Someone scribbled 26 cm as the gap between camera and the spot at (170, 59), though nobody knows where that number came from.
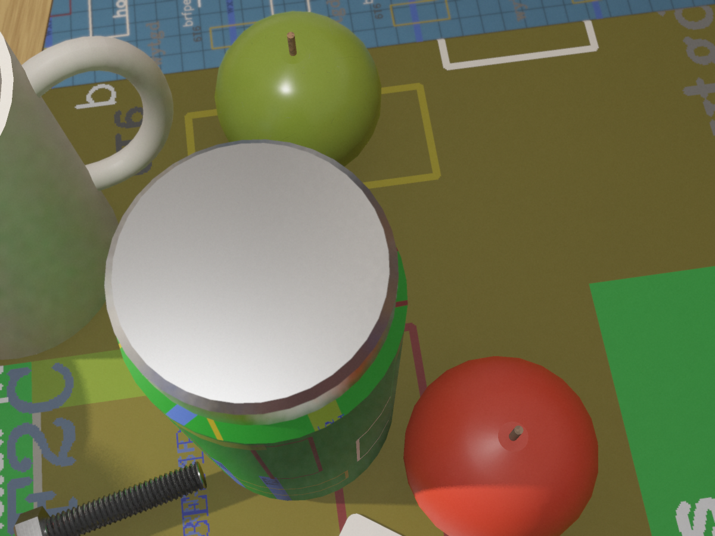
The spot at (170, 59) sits 139.4 cm from the camera.
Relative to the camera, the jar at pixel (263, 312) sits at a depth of 18.6 cm.
